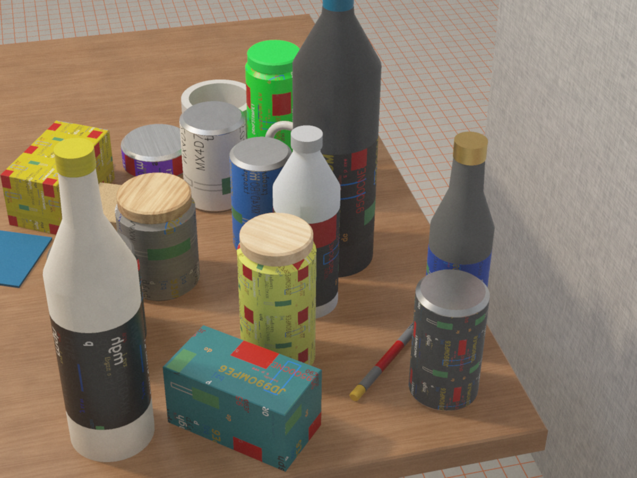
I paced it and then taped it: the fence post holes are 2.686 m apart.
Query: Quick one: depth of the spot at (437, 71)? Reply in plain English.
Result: The depth of the spot at (437, 71) is 3.134 m.
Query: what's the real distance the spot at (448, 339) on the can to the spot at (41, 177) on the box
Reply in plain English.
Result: The 3D distance between the spot at (448, 339) on the can and the spot at (41, 177) on the box comes to 0.512 m.
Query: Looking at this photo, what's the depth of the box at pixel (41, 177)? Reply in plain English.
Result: The depth of the box at pixel (41, 177) is 1.252 m.
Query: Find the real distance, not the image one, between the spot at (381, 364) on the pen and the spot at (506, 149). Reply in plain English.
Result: A straight line from the spot at (381, 364) on the pen to the spot at (506, 149) would be 0.885 m long.
